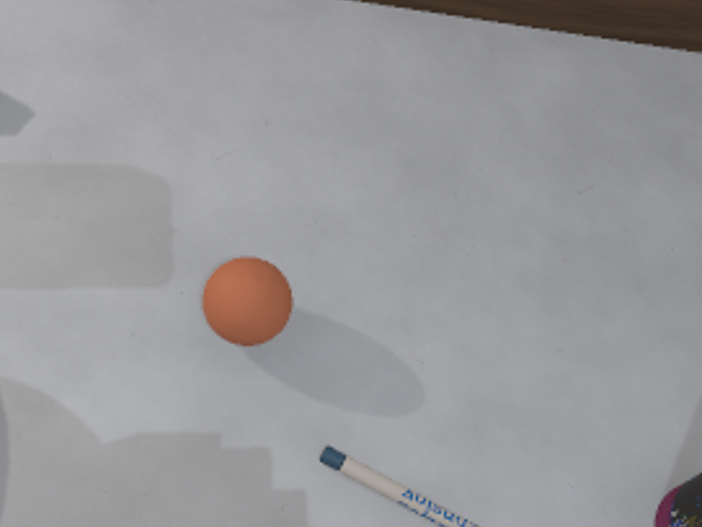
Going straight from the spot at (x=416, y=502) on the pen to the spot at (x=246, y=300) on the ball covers 4.8 in.
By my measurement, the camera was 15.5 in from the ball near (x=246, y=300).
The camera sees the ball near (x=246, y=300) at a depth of 15.5 in.
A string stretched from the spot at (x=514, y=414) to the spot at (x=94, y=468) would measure 8.2 in.
